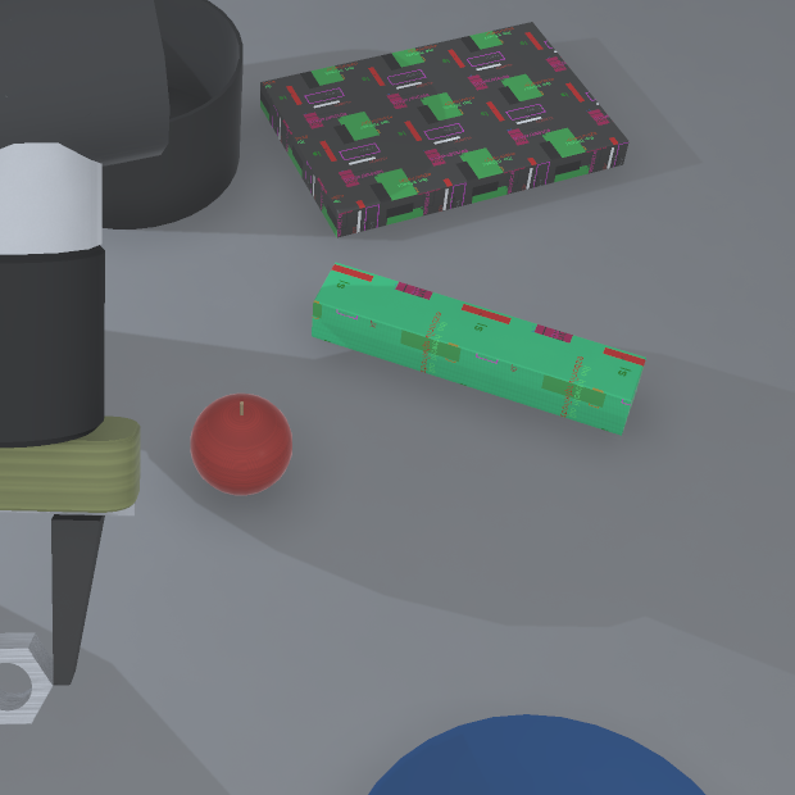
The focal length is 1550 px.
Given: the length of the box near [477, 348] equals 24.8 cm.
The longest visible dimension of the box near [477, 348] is 24.8 cm.
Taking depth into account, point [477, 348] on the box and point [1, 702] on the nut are 52.7 cm apart.
